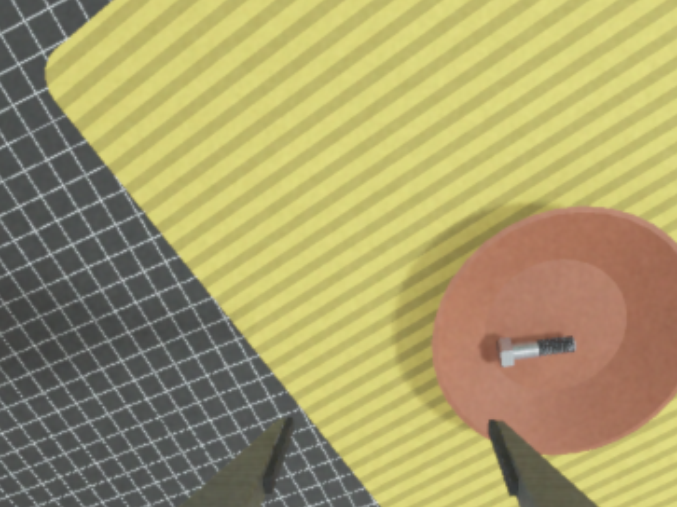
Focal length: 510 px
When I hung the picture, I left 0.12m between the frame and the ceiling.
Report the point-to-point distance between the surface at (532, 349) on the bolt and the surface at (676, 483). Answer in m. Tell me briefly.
Somewhere around 0.151 m.
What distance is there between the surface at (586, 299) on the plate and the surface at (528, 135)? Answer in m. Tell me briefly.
Just about 0.095 m.
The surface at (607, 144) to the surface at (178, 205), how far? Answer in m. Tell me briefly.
That's roughly 0.225 m.
